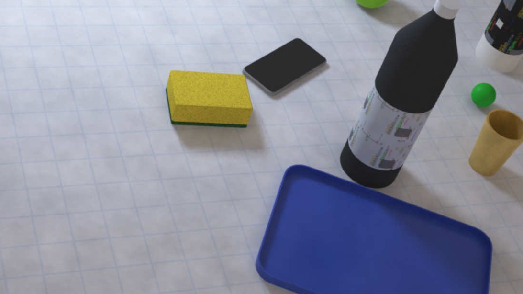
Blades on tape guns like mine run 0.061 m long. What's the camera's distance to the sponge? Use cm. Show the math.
Physical span ≈ 8.0 cm
Opposite edges: (208, 126), (210, 73)
Span in the image = √((210 − 208)² + (126 − 73)²) = 53 px
Focal length ≈ 980 px
Distance from the camera = focal length × physical span / span in the image = 980 × 8.0 / 53 = 147.9 cm
